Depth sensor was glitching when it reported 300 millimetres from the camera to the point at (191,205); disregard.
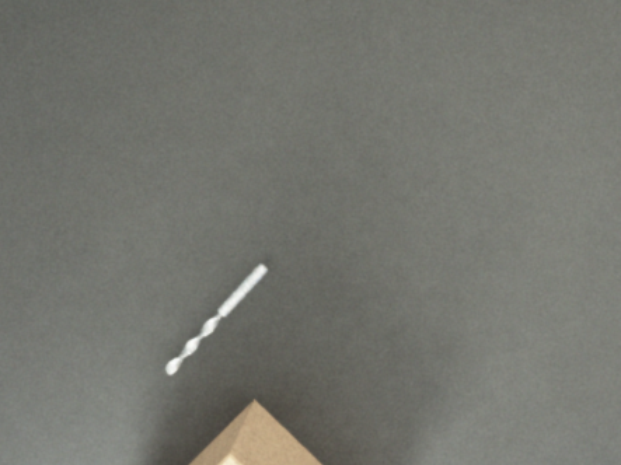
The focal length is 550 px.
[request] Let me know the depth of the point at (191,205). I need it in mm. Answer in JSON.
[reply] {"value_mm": 239}
